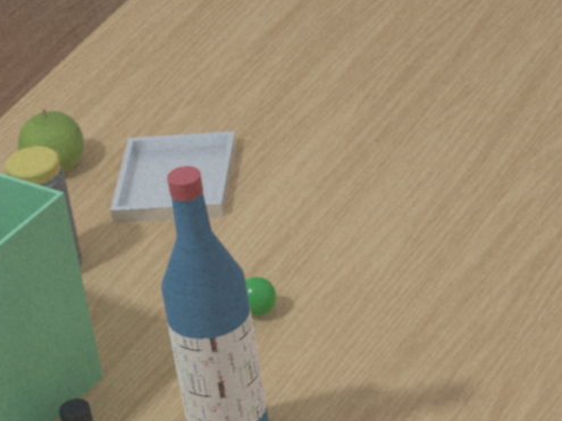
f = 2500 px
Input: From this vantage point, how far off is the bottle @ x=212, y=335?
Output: approx. 223 centimetres
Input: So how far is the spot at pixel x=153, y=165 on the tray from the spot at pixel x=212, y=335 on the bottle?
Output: approx. 56 centimetres
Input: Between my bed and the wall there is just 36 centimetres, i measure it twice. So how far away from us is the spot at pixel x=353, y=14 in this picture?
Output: approx. 298 centimetres
